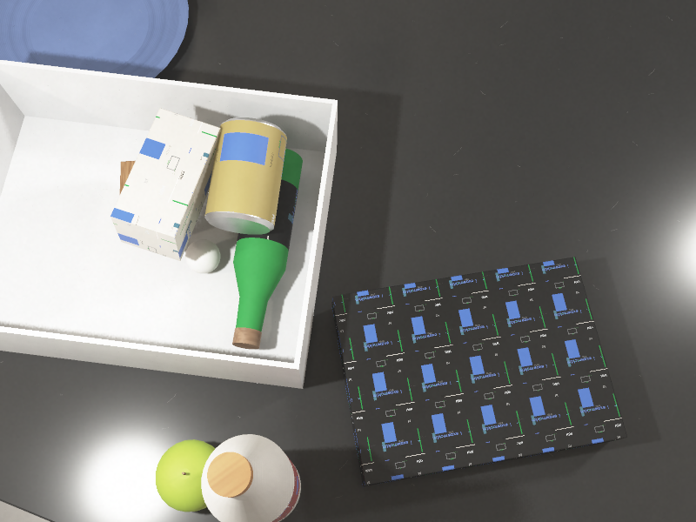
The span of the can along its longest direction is 0.12 metres.
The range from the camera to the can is 0.75 metres.
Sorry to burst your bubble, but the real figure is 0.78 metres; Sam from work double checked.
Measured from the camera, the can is 0.78 metres away.
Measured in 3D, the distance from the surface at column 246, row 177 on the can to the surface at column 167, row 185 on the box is 0.08 metres.
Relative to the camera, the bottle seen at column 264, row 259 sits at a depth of 0.83 metres.
